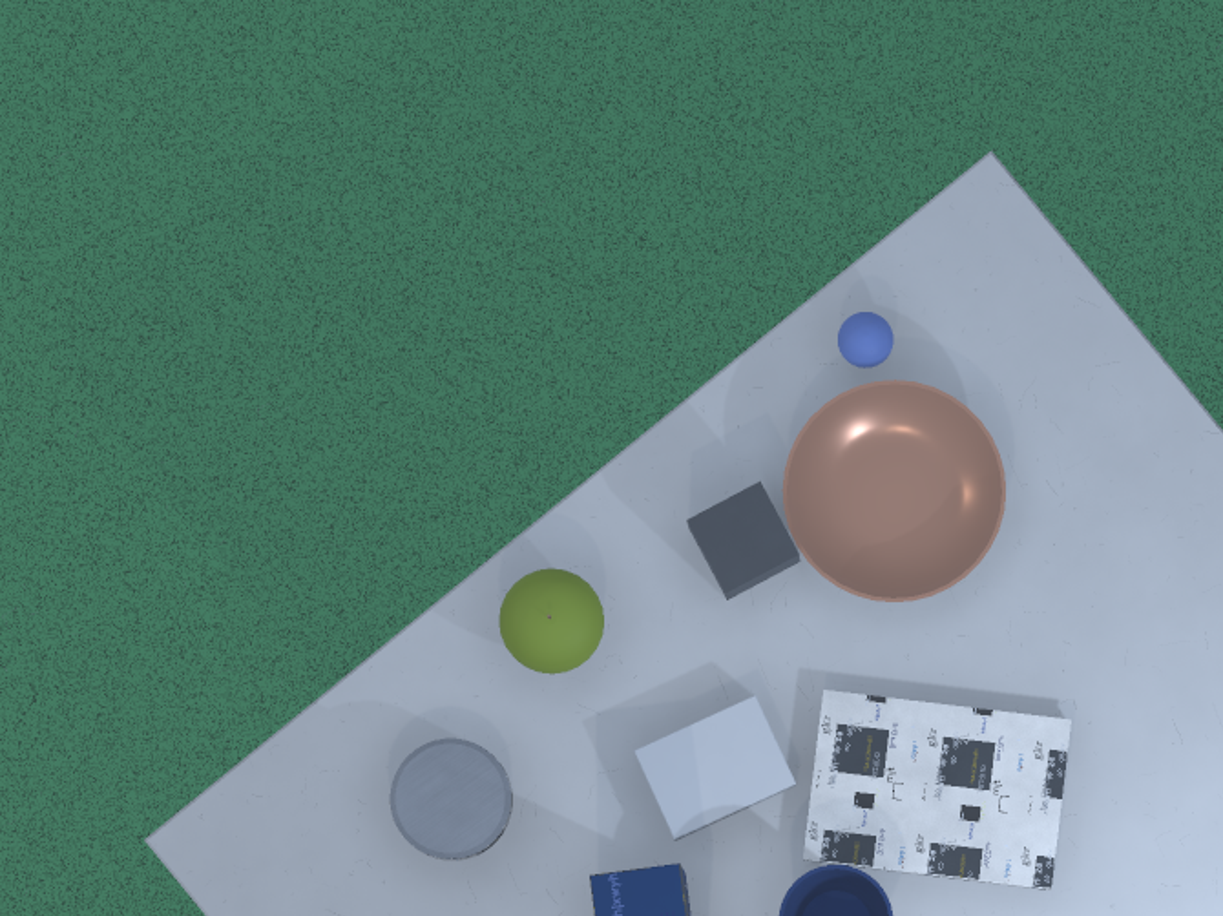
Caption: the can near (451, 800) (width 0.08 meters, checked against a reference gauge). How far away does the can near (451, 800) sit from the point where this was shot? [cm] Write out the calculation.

True size ≈ 8.0 cm (given)
Endpoints: (391, 800), (512, 800)
Size in the image = 512 - 391 = 121 px
Focal length ≈ 6650 px
Depth = focal length · true size / size in the image = 6650 · 8.0 / 121 = 439.7 cm
